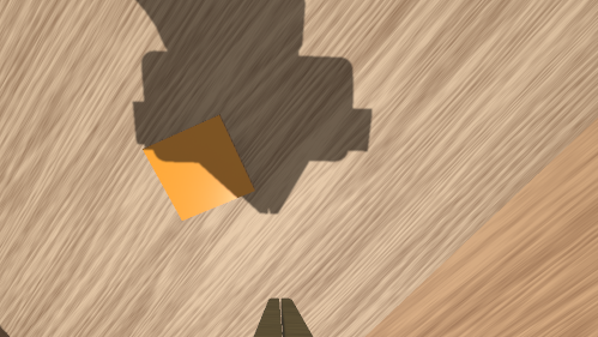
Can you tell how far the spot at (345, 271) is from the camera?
21.3 cm
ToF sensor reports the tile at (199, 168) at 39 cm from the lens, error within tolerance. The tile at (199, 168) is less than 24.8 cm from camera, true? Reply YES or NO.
NO
